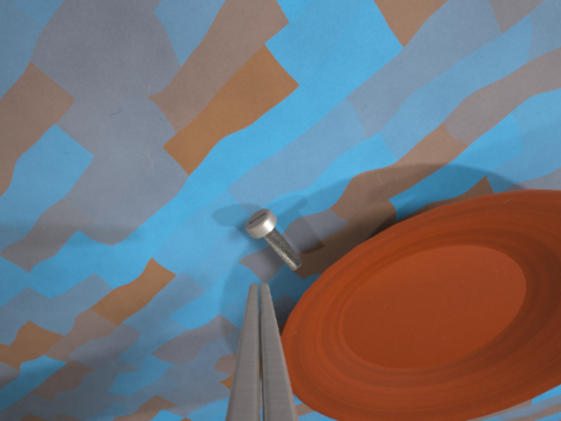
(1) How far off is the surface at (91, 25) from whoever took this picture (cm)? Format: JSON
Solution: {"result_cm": 9.1}
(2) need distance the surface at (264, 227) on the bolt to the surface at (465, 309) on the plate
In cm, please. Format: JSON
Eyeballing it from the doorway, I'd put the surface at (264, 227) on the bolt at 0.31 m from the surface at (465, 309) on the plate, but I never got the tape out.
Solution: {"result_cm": 14.8}
